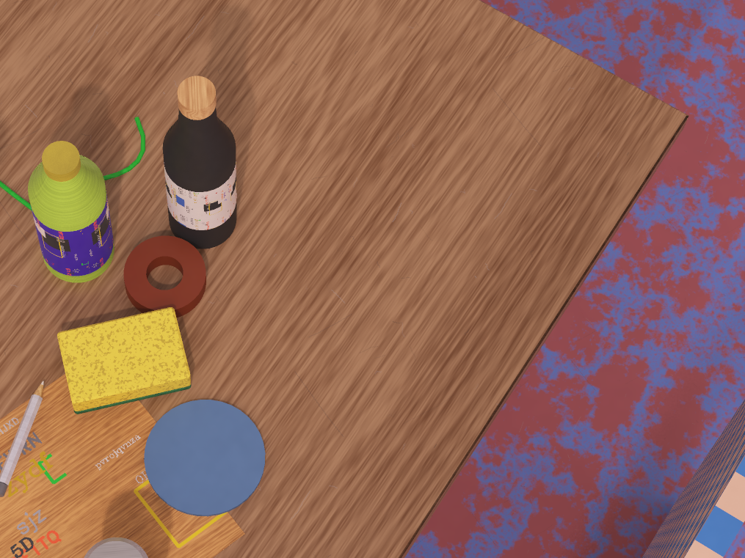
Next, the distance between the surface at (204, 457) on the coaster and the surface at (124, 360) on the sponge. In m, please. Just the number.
0.11
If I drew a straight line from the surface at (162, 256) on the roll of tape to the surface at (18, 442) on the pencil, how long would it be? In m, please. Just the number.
0.2
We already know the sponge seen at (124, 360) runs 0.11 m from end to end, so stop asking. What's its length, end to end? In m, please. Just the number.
0.11
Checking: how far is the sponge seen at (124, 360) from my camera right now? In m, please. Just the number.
1.83
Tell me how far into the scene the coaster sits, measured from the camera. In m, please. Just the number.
1.82
